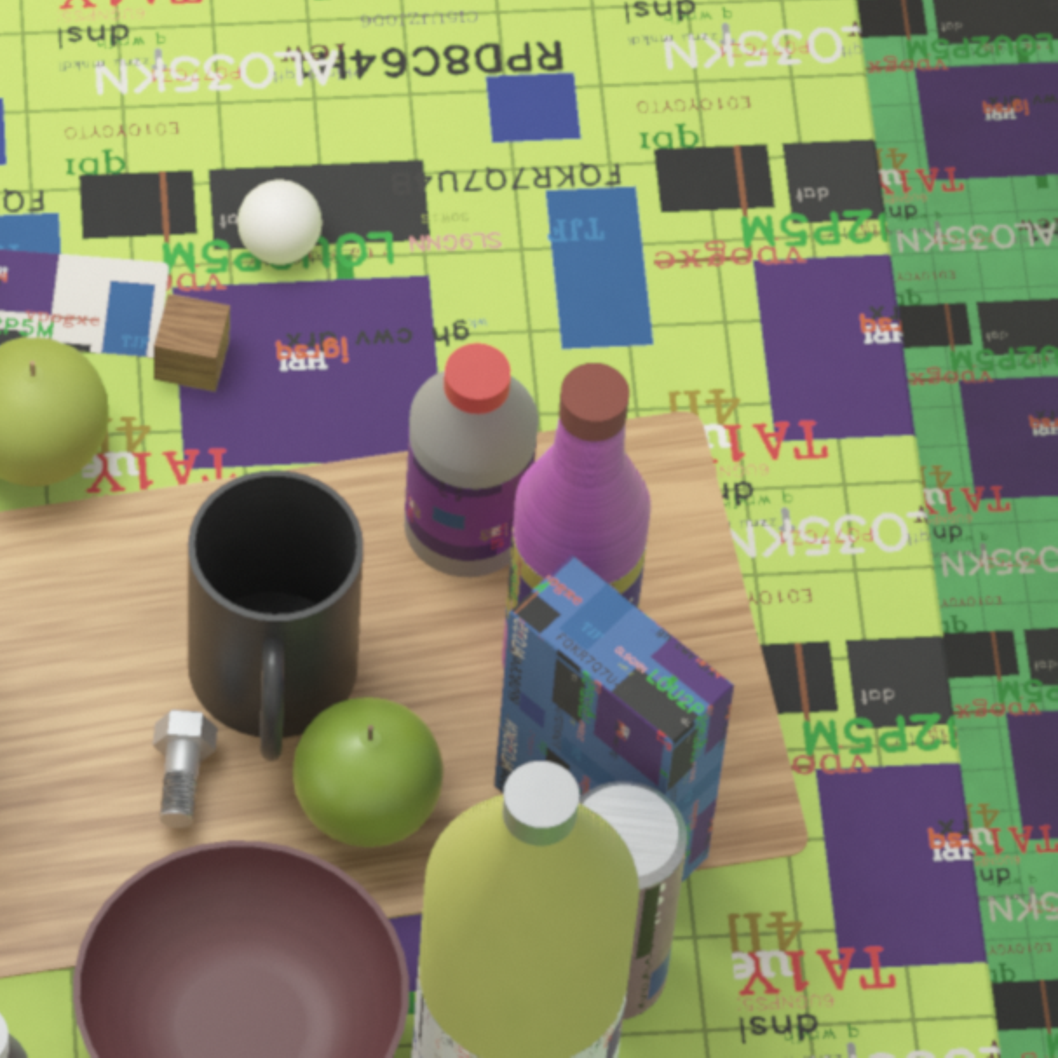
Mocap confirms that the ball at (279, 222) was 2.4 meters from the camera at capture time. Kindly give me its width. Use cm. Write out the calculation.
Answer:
Depth = 240.0 cm (given)
Opposite edges: (239, 223), (319, 223)
Apparent span = 319 − 239 = 80 px
Focal length ≈ 6300 px
True span = depth × apparent span / focal length = 240.0 × 80 / 6300 = 3.0 cm
